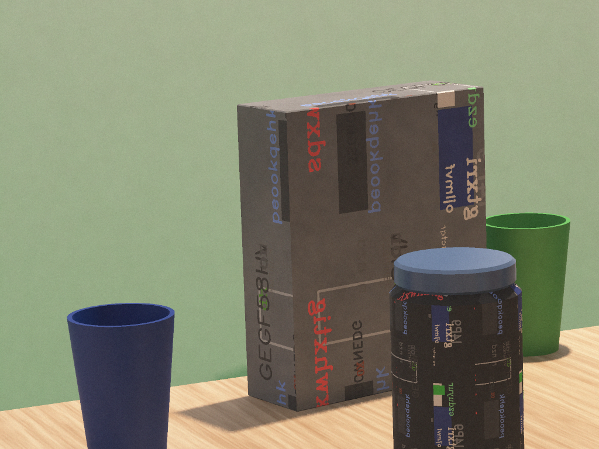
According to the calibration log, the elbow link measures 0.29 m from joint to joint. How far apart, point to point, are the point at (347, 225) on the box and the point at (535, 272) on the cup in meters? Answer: Just about 0.18 m.
